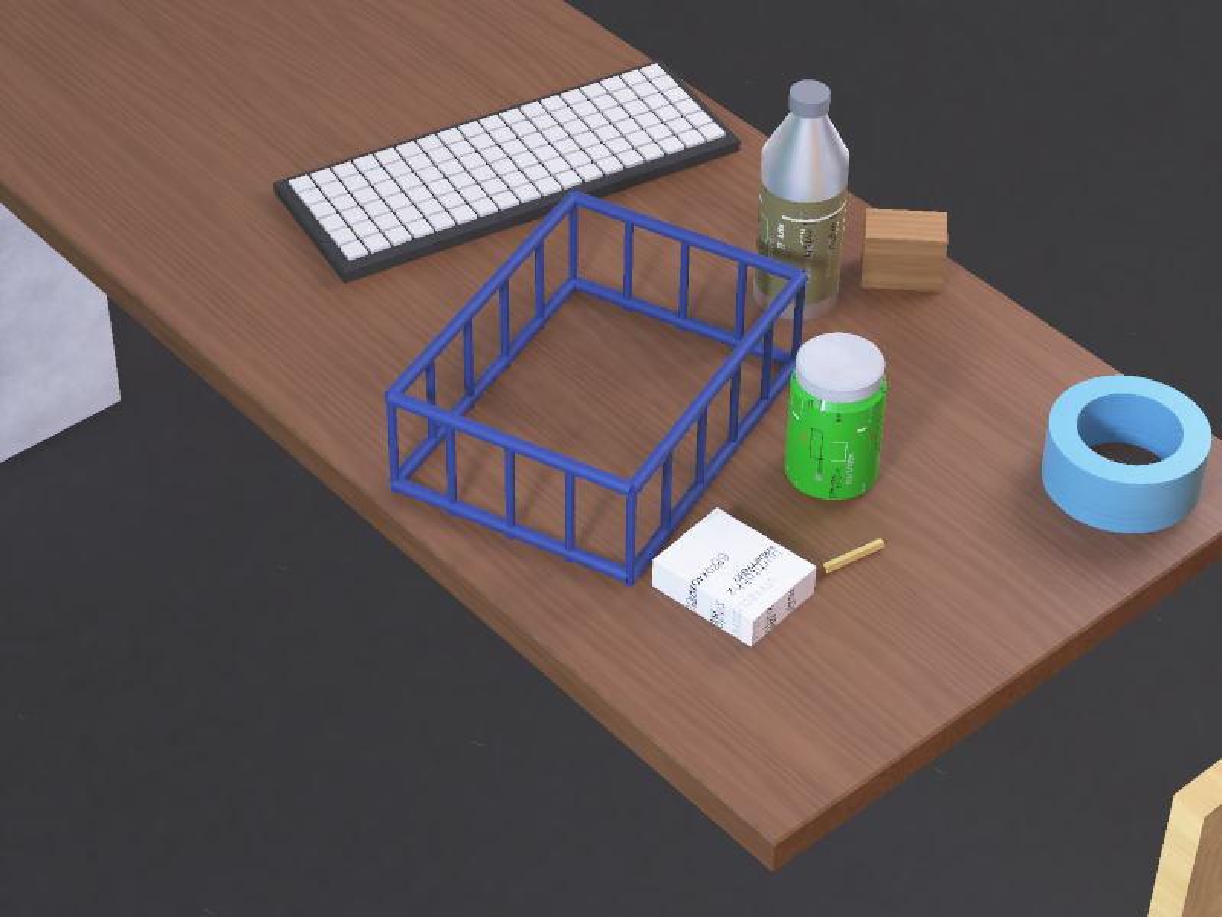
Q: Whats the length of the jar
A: Around 12 centimetres long.
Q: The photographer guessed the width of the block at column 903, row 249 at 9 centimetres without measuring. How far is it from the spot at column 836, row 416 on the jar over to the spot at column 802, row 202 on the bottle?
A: 21 centimetres
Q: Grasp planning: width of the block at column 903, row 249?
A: It measures about 6 centimetres.
